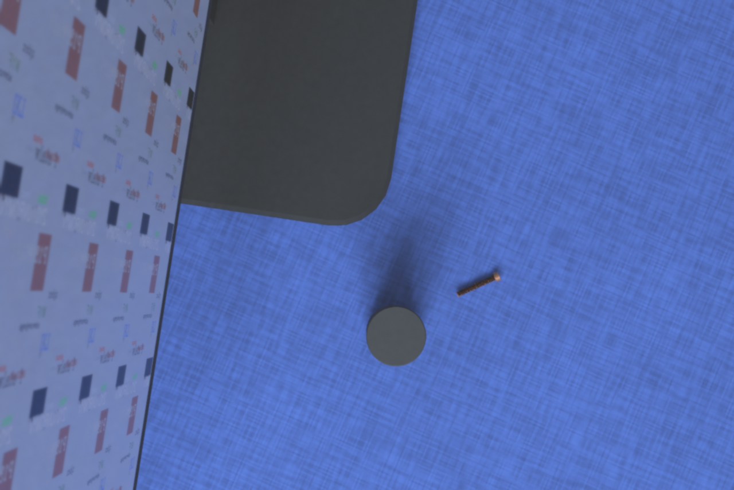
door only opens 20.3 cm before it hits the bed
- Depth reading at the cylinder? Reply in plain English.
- About 50 cm from the camera.
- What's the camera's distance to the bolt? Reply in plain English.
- 55.9 cm.
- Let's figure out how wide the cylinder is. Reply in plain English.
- Around 2.4 cm across.
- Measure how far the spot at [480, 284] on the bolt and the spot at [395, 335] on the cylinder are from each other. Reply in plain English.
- Straight line: 7.4 cm.
